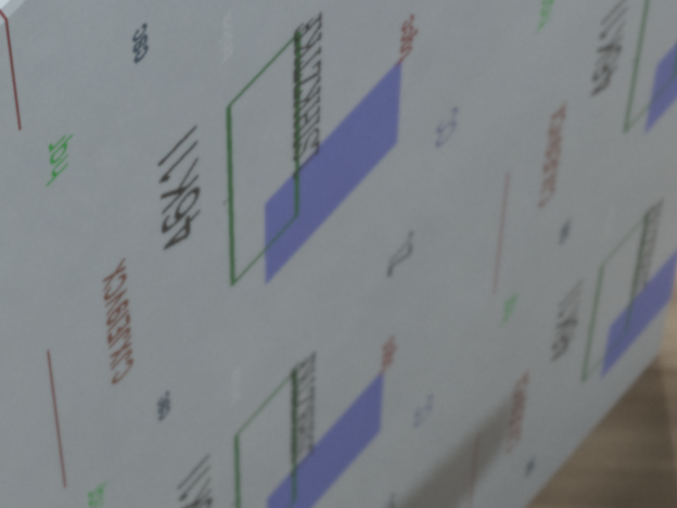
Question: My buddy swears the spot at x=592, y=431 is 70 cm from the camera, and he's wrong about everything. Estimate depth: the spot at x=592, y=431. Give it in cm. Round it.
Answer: 68

